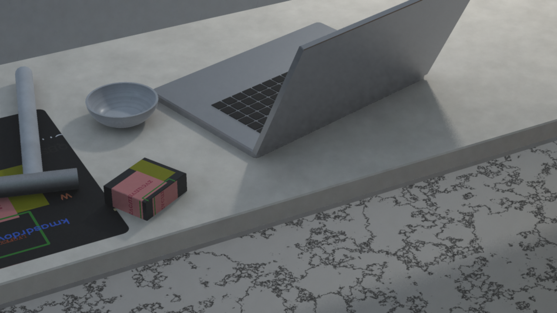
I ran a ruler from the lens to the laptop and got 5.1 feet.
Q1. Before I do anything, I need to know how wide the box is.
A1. Roughly 0.3 feet

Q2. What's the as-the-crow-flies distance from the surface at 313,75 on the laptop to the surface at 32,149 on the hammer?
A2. Roughly 1.3 feet

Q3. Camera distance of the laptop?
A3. 5.1 feet

